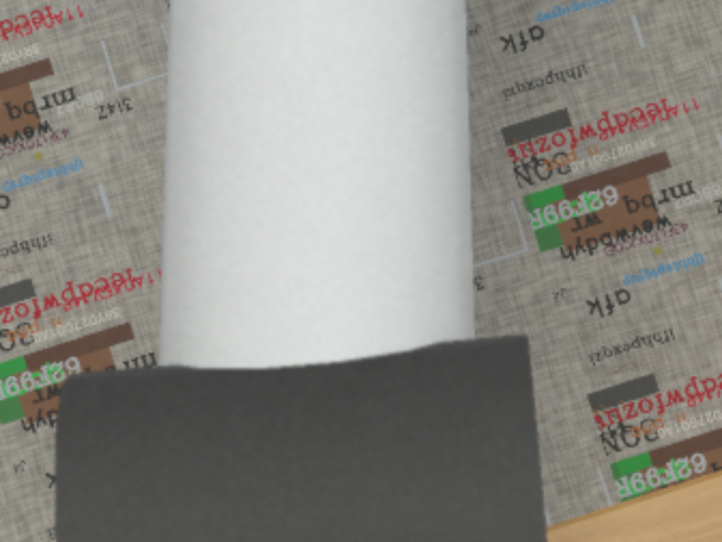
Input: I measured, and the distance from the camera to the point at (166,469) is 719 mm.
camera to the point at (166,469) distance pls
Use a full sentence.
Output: The camera sees the point at (166,469) at a depth of 719 mm.
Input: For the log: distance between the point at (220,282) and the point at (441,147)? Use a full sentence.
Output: The straight-line distance between the point at (220,282) and the point at (441,147) is 64 mm.
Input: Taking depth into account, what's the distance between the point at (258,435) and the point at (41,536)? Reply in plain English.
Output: Straight-line distance, the point at (258,435) to the point at (41,536): 1655 mm.
